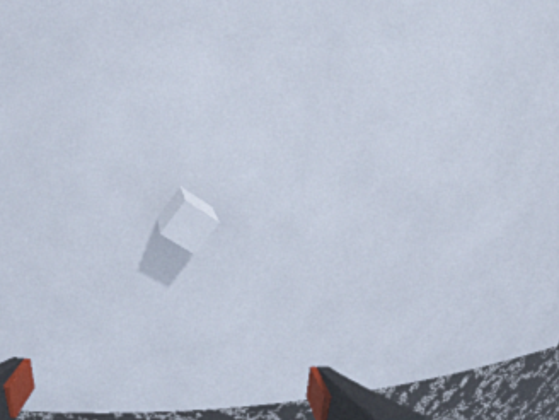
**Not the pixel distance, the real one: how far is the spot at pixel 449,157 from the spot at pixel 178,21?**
Looks like 11.2 inches.

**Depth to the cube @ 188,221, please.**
About 12.4 inches.

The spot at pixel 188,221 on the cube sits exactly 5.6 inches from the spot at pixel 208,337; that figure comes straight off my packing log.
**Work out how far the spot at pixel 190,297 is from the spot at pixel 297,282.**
I get 4 inches.

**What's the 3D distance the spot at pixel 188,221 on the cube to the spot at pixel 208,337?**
It comes to 5.6 inches.

